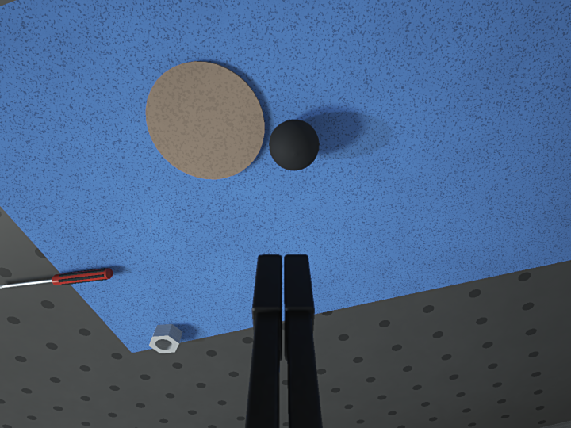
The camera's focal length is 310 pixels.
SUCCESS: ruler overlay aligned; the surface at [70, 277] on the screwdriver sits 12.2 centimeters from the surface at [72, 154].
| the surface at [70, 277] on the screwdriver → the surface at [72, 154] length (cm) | 12.2 |
